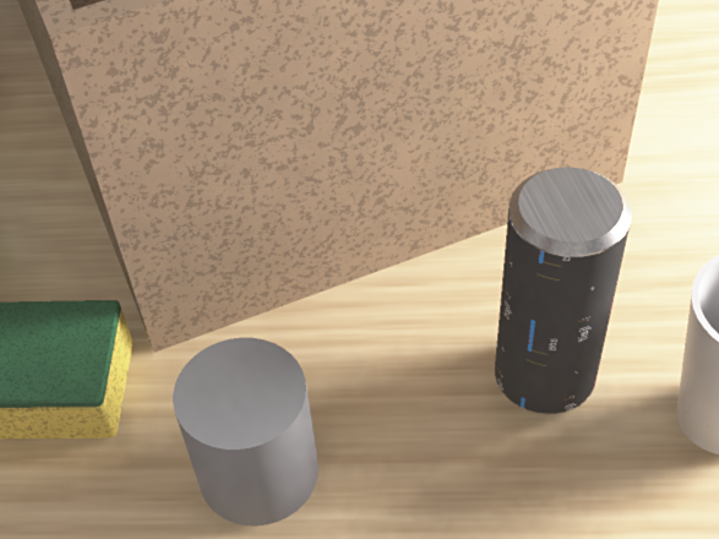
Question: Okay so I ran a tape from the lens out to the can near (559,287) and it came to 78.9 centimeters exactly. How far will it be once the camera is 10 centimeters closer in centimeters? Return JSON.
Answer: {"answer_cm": 68.9}

